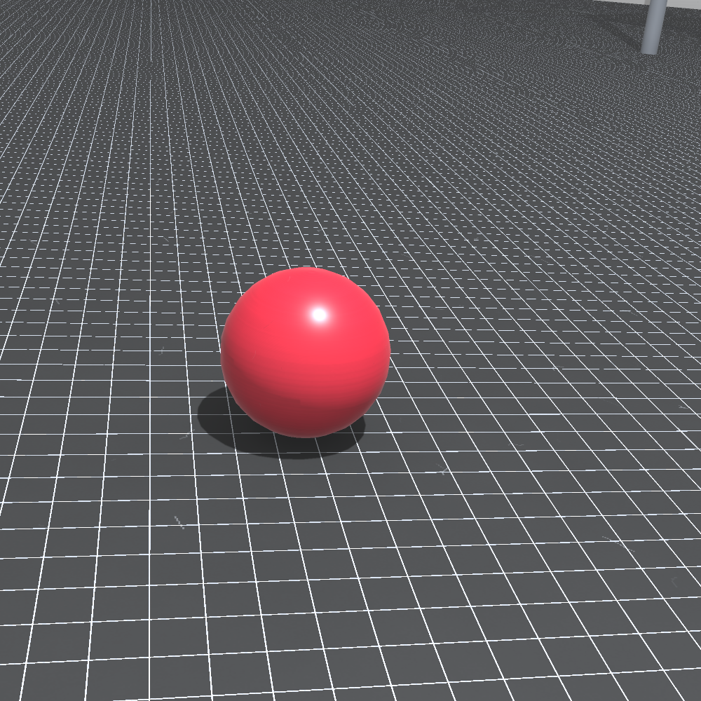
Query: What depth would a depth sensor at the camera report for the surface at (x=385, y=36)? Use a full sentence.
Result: The depth of the surface at (x=385, y=36) is 160.2 centimetres.
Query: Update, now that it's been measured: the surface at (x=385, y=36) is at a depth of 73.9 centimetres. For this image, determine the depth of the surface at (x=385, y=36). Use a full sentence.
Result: In camera coordinates, the surface at (x=385, y=36) has a depth of 73.9 centimetres.
